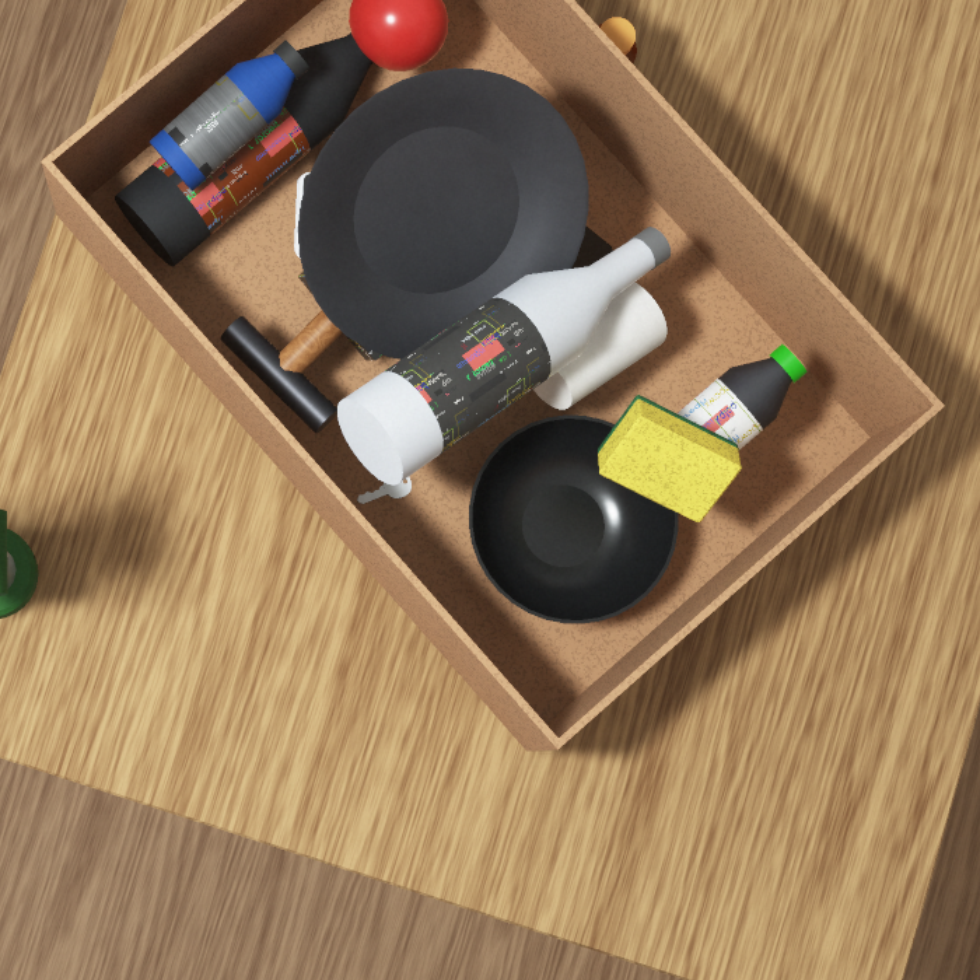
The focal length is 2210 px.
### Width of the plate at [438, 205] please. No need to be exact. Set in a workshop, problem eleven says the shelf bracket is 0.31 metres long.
About 0.2 metres.

